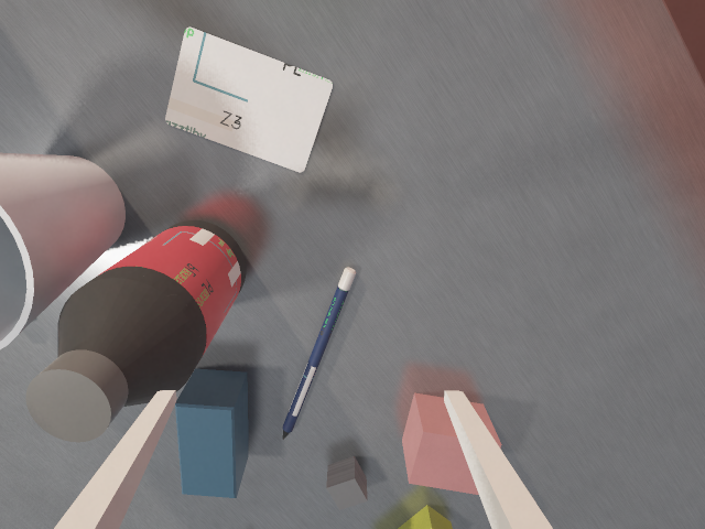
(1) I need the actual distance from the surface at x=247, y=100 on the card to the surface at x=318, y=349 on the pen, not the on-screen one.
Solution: 16.1cm.
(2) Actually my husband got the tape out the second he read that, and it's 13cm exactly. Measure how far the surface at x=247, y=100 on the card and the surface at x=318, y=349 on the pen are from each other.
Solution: 13cm.
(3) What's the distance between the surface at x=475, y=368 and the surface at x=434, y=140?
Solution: 12.5cm.
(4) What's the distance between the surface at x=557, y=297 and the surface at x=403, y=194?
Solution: 9.7cm.
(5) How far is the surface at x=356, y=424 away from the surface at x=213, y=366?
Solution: 9cm.
